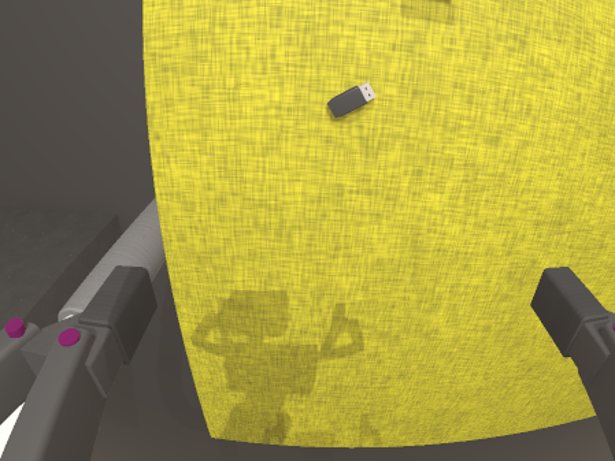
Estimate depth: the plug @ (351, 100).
28.8 centimeters
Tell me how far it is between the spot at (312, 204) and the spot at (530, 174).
21.8 centimeters
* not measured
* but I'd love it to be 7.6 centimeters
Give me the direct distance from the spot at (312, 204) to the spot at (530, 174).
21.8 centimeters
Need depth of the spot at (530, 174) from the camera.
31.9 centimeters
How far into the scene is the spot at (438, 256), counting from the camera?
36.8 centimeters
